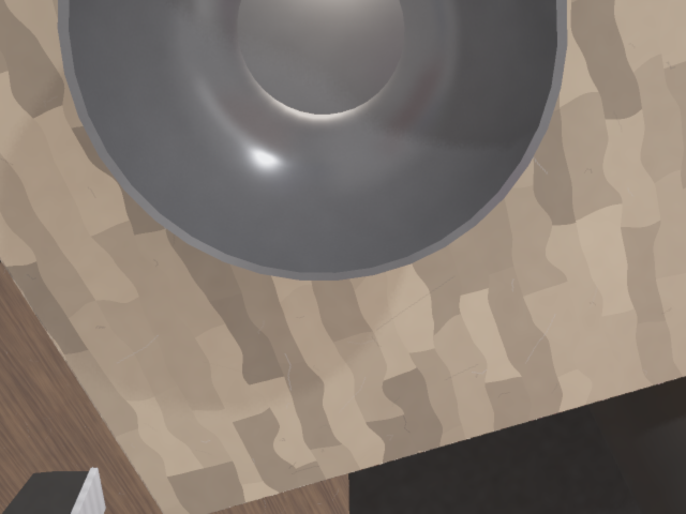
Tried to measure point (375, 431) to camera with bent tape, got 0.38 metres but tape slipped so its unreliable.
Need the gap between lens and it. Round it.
Point (375, 431) sits about 0.34 metres away.
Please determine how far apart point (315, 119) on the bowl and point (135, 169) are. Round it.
About 0.07 metres apart.
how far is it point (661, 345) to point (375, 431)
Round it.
Around 0.14 metres, point to point.
